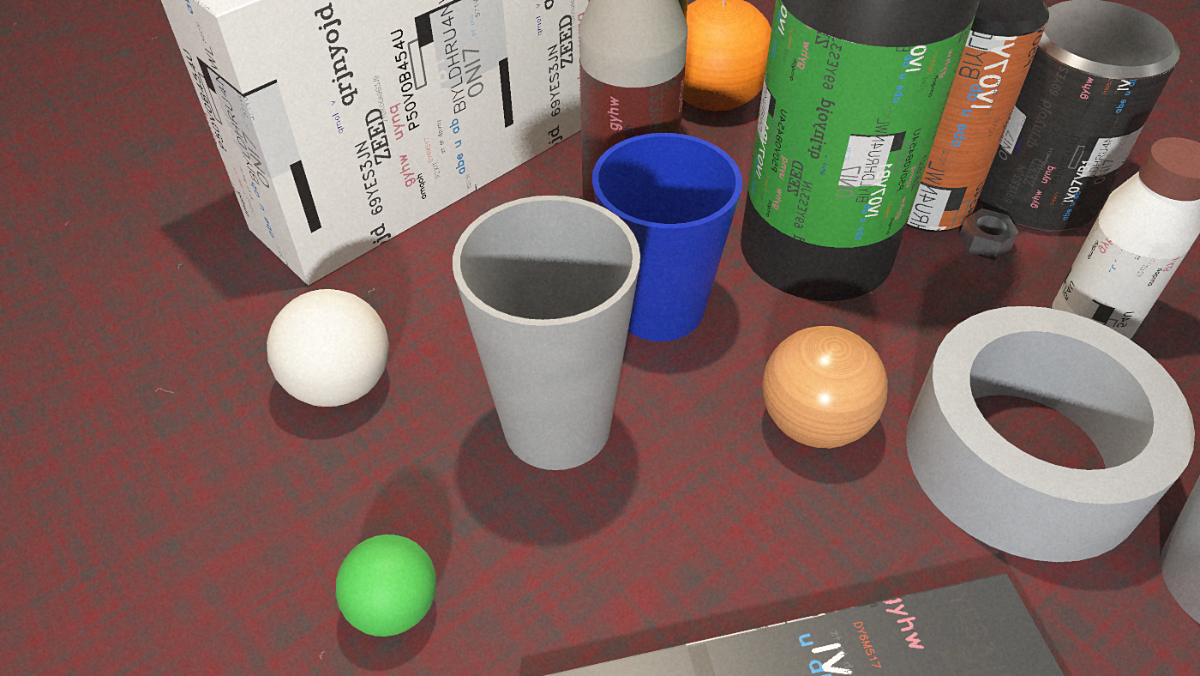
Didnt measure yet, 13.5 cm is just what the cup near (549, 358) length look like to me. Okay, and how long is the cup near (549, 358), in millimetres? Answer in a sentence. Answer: The span of the cup near (549, 358) along its longest direction is 121 millimetres.
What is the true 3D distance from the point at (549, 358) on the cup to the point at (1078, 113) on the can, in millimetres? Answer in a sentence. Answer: Taking depth into account, the point at (549, 358) on the cup and the point at (1078, 113) on the can are 320 millimetres apart.
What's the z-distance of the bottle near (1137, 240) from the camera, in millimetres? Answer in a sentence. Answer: The camera is separated from the bottle near (1137, 240) by 433 millimetres.
